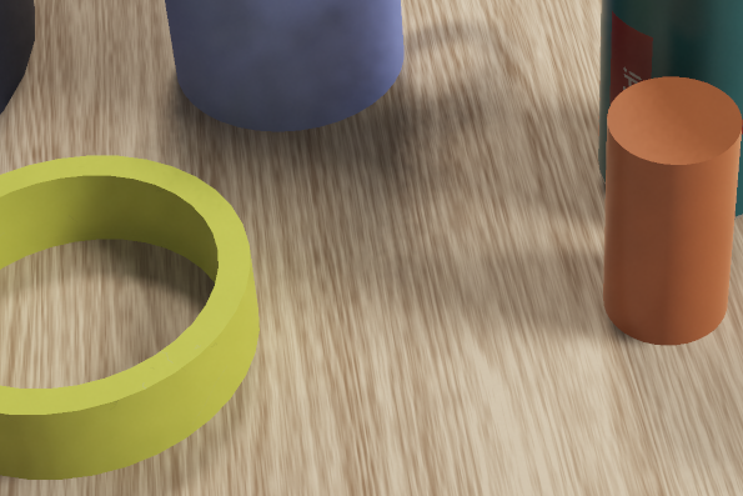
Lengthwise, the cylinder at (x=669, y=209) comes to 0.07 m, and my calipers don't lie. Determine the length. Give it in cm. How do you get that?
Physical size ≈ 7.0 cm (your figure)
Answer: 7.0 cm
